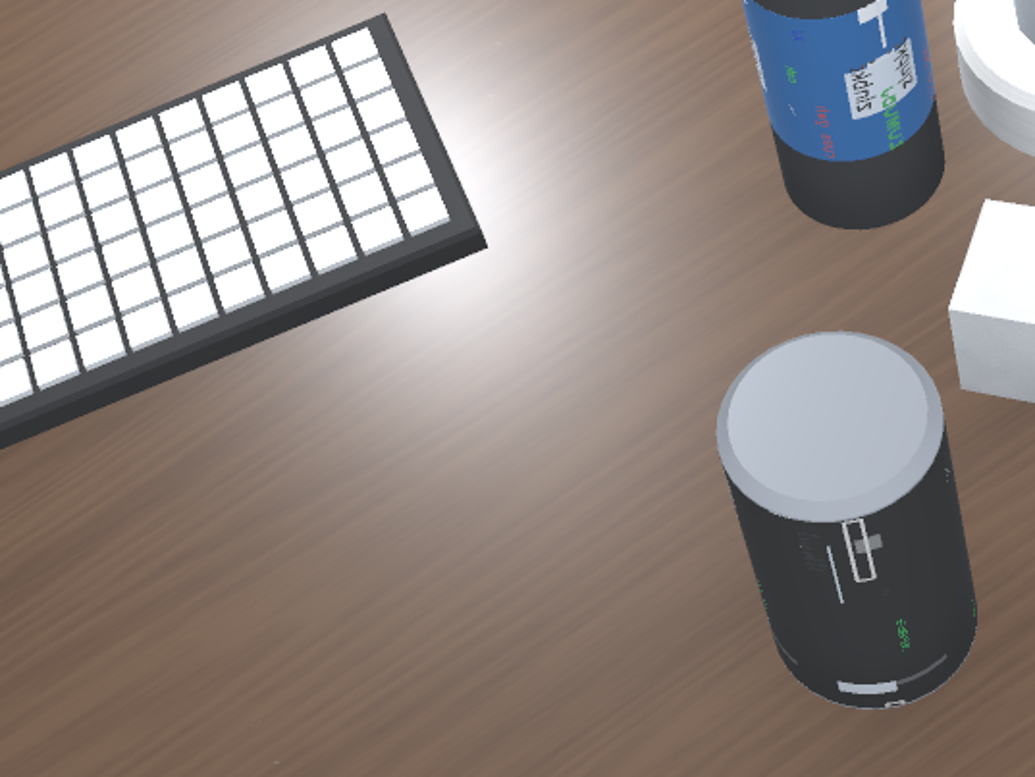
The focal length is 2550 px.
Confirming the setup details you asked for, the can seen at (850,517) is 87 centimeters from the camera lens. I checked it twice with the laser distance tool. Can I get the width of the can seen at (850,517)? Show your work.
Depth ≈ 87.0 cm (from the question)
Opposite edges: (748, 550), (956, 490)
Span in pixels = √((956 - 748)² + (550 - 490)²) = 216 px
Physical span = depth × span in pixels / focal length = 87.0 × 216 / 2550 = 7.4 cm
